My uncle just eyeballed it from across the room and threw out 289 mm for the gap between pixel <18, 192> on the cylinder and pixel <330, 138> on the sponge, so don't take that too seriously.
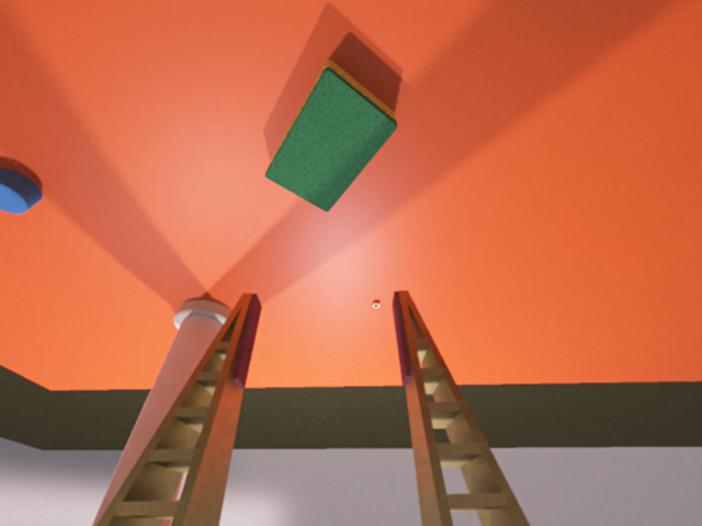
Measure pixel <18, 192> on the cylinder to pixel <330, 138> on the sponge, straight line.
Just about 306 mm.
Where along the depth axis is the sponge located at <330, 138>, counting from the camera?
About 240 mm.
